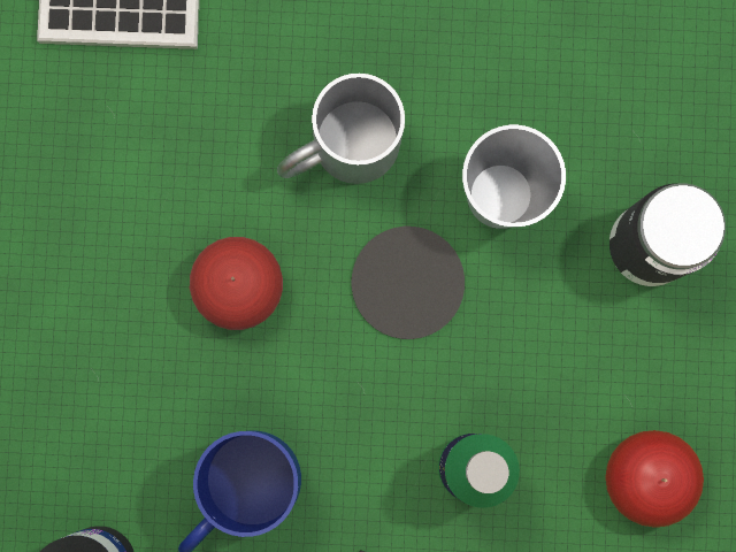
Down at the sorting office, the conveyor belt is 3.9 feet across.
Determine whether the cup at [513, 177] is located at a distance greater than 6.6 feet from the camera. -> No.
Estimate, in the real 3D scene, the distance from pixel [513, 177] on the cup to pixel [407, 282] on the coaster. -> 0.4 feet or so.
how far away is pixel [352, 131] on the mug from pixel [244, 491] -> I'd say 1 foot.
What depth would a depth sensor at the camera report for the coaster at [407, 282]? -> 4.4 feet from the camera.
